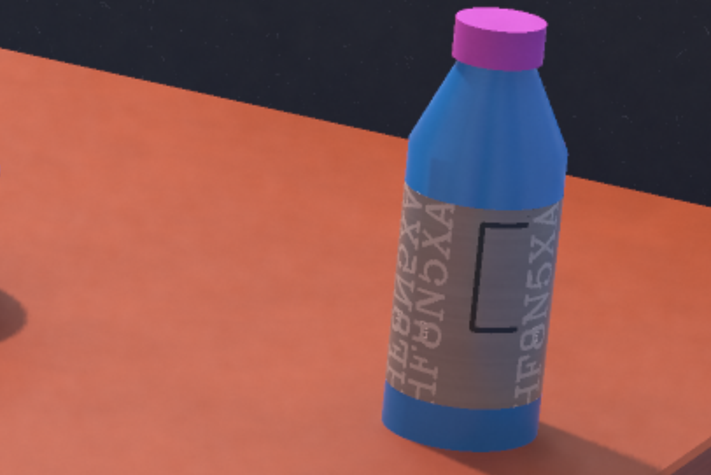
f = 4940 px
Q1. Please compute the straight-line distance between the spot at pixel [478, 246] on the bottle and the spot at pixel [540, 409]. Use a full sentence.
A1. The Euclidean distance from the spot at pixel [478, 246] on the bottle to the spot at pixel [540, 409] measures 0.07 m.

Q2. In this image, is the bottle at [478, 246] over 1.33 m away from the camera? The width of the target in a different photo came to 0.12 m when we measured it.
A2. Yes

